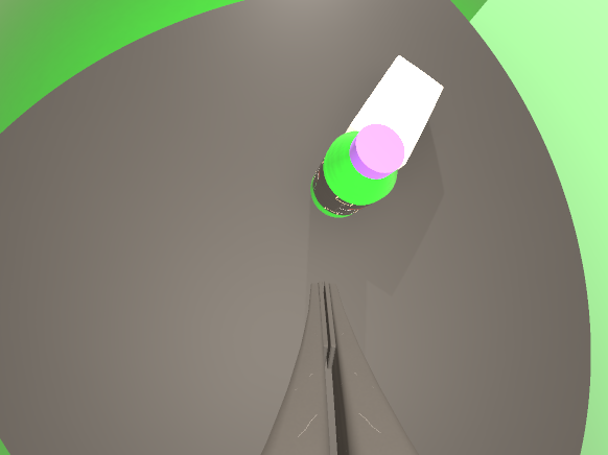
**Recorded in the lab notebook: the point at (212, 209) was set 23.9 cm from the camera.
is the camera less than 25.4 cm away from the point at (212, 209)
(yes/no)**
yes

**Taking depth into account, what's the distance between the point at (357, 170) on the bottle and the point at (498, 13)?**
68 cm

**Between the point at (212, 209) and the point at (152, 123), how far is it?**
11.4 cm

